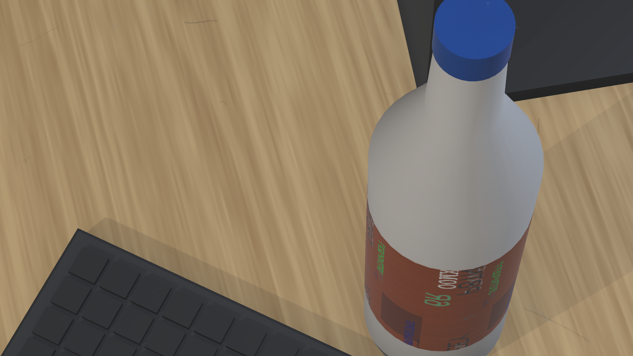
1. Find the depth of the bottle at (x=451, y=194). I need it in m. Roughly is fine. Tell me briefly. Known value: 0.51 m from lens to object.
That's 0.51 m.
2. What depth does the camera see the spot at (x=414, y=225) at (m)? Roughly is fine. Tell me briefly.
Depth: 0.52 m.
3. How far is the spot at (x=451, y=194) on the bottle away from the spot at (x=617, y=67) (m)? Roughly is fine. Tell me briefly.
It comes to 0.21 m.
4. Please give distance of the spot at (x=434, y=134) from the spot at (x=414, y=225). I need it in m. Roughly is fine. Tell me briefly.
It comes to 0.04 m.
